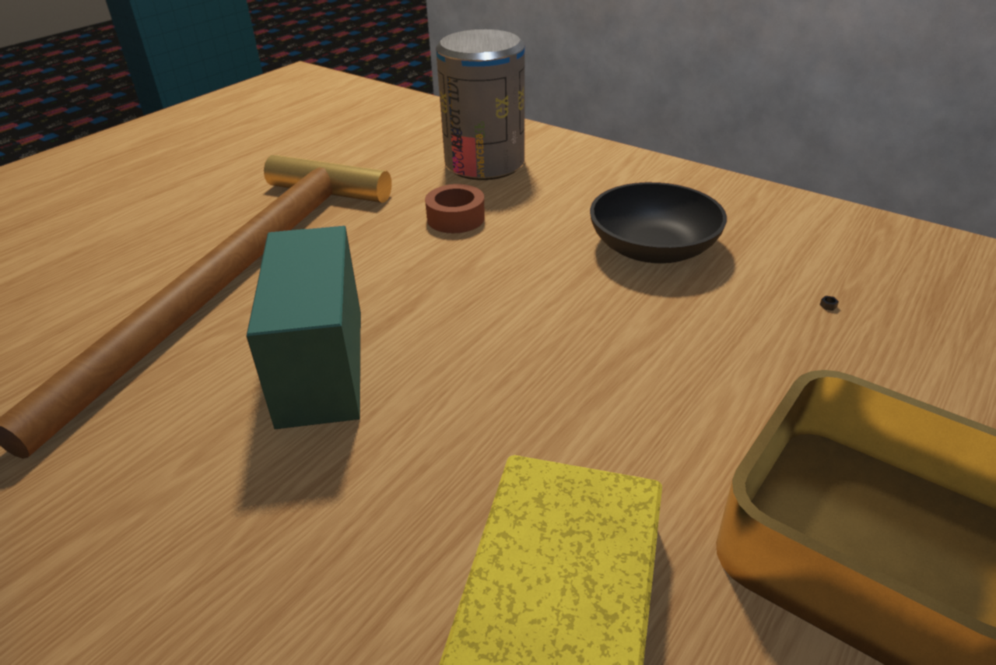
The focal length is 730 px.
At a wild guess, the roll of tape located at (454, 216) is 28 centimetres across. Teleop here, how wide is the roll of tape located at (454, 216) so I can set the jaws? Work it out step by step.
Depth ≈ 56.8 cm
Edges: (426, 209), (484, 209)
Span in pixels = 484 - 426 = 58 px
Actual span = depth · span in pixels / focal length = 56.8 · 58 / 730 = 4.5 cm
